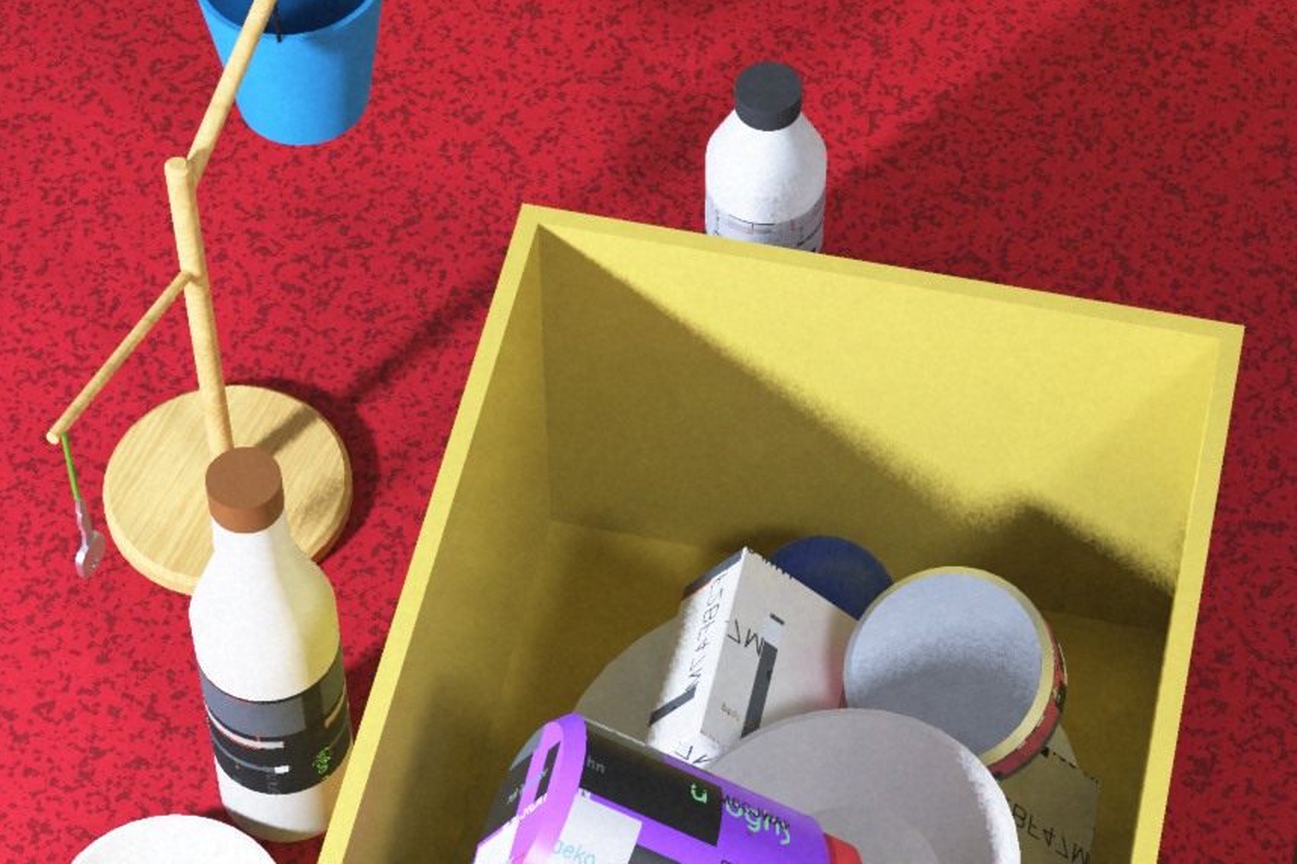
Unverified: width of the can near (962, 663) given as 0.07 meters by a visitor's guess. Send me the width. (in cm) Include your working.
Distance from the camera ≈ 156.0 cm
Opposite edges: (864, 612), (1062, 713)
Apparent size = √((1062 − 864)² + (713 − 612)²) = 222 px
Focal length ≈ 3940 px
True size = distance from the camera × apparent size ÷ focal length = 156.0 × 222 ÷ 3940 = 8.8 cm
